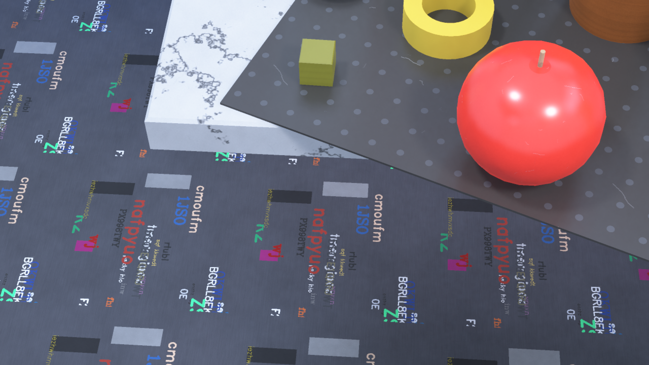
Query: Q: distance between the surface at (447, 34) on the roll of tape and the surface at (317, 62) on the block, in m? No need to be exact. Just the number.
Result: 0.08
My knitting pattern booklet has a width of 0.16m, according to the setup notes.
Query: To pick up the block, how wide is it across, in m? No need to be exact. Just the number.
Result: 0.02
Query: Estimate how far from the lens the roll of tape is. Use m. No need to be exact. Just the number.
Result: 0.63
